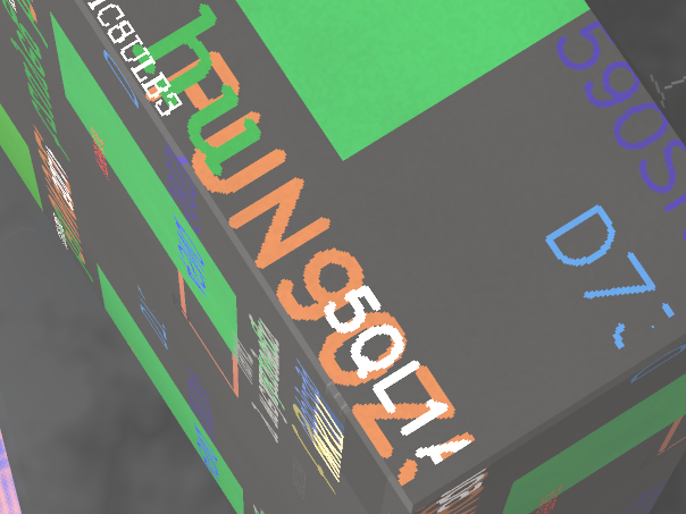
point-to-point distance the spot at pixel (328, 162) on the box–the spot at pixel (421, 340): 3cm.
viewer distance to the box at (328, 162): 48cm.
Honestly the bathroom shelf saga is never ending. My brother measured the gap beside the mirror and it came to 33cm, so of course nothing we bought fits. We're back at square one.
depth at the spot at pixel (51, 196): 66cm.
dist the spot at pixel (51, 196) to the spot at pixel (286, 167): 19cm.
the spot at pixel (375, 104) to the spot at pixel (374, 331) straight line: 3cm.
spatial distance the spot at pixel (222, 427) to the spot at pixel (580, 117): 15cm.
